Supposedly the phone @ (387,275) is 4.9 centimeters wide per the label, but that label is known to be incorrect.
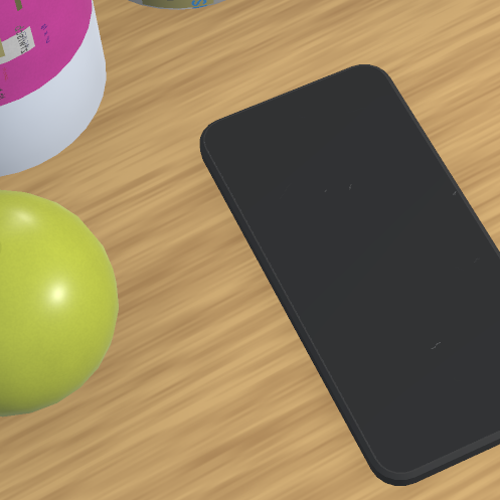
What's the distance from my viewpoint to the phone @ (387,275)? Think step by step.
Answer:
Physical size ≈ 7.6 cm
Edge pixels: (291, 321), (478, 219)
Size in the image = √((478 - 291)² + (321 - 219)²) = 213 px
Focal length ≈ 1670 px
Depth = focal length · physical size / size in the image = 1670 · 7.6 / 213 = 59.6 cm
